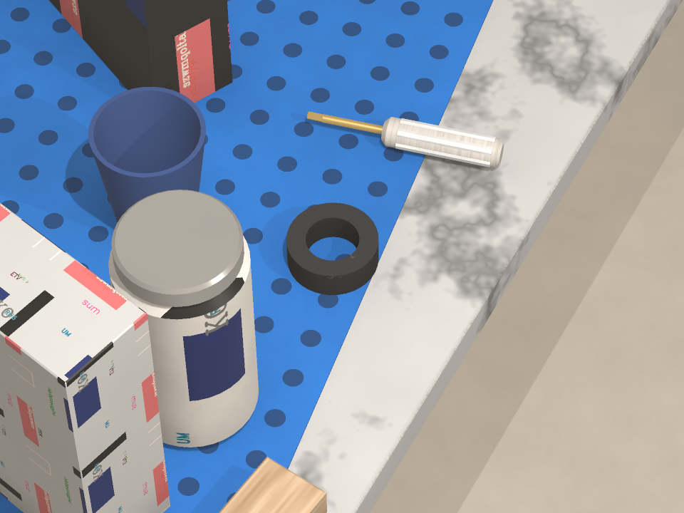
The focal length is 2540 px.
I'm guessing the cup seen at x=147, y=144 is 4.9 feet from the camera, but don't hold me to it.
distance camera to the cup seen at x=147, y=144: 5 feet
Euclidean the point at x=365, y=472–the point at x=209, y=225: 0.6 feet
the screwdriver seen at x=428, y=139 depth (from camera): 5.1 feet
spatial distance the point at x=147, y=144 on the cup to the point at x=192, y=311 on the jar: 0.7 feet
